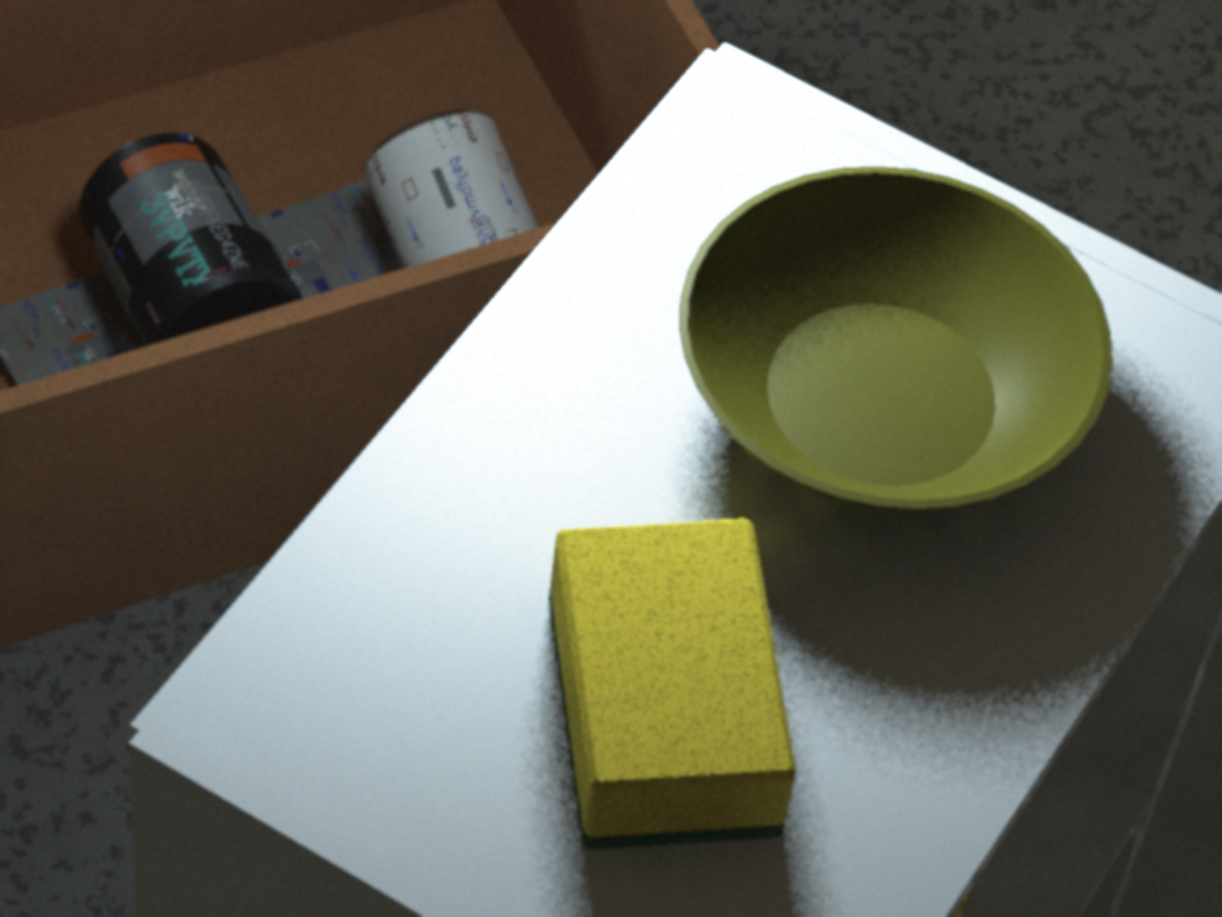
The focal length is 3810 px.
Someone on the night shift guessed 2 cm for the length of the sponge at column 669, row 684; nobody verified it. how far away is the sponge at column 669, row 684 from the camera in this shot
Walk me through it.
Real size ~ 9.2 cm
Opposite edges: (650, 524), (693, 840)
Apparent size = sqrt((693 - 650)**2 + (840 - 524)**2) = 319 px
Depth = focal length * real size / apparent size = 3810 * 9.2 / 319 = 109.9 cm
